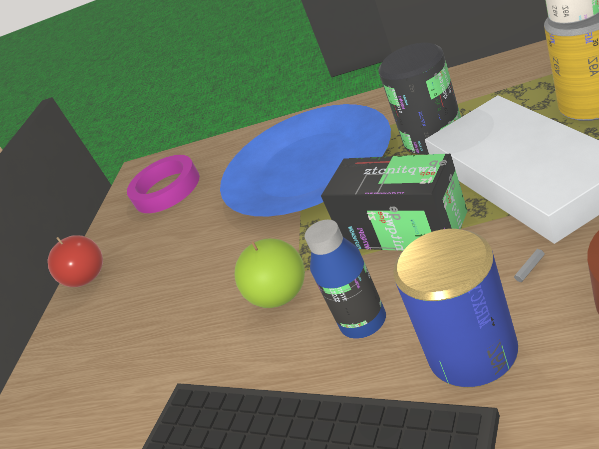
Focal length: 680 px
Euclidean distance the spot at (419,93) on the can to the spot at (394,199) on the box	16.4 centimeters
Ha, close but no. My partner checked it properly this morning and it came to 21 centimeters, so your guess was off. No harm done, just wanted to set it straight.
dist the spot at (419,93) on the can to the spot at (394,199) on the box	21 centimeters
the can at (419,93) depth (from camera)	95 centimeters
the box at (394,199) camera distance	81.7 centimeters
